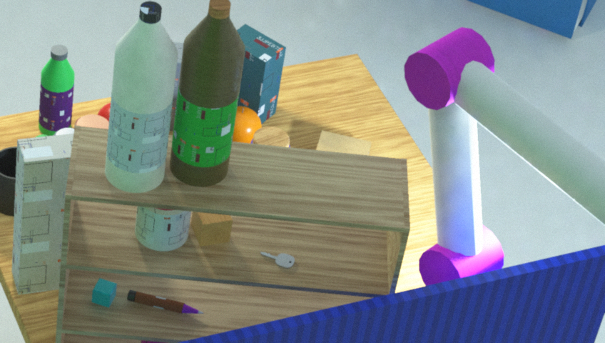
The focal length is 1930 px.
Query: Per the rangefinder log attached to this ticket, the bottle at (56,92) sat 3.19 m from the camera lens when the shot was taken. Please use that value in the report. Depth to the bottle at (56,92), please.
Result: 3.19 m
